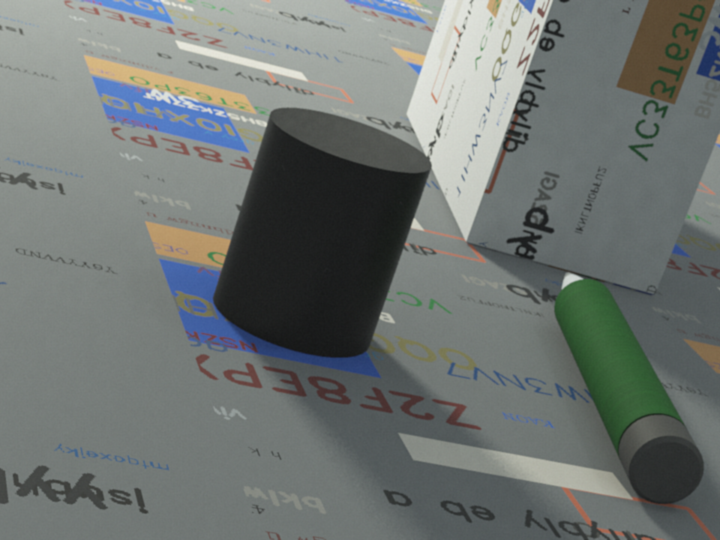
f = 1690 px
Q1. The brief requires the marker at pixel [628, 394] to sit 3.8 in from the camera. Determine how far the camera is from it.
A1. 15 in.

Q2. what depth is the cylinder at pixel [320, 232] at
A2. 14.6 in.

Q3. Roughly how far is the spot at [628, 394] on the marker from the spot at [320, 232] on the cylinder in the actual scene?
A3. 3.1 in.

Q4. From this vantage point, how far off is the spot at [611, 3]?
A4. 19 in.

